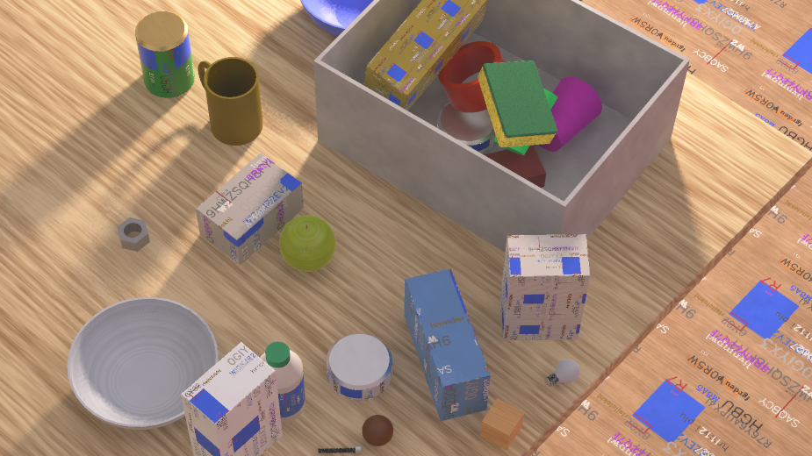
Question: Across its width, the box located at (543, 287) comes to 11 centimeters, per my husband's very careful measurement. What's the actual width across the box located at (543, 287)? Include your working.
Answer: Actual span ~ 11.0 cm (as stated)
There's nothing to calculate: the width is 11.0 cm.
